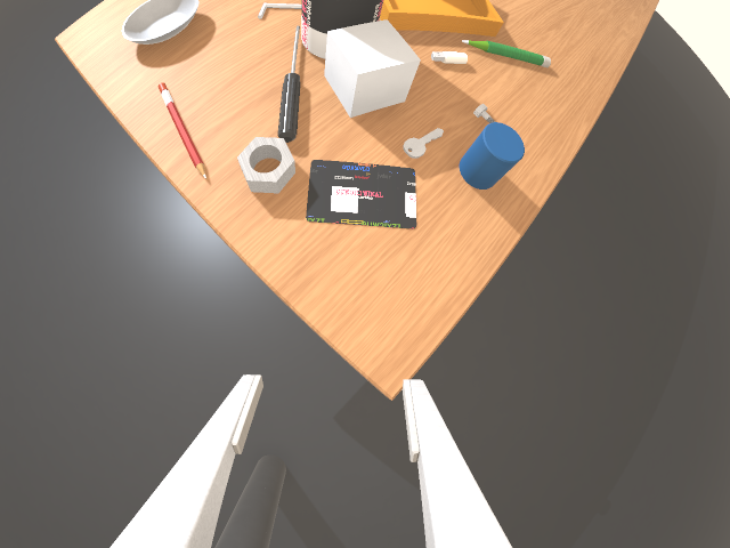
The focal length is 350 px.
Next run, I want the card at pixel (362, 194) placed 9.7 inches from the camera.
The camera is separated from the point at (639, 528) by 40 inches.
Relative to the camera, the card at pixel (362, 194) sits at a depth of 10.7 inches.
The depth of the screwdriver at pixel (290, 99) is 10.5 inches.
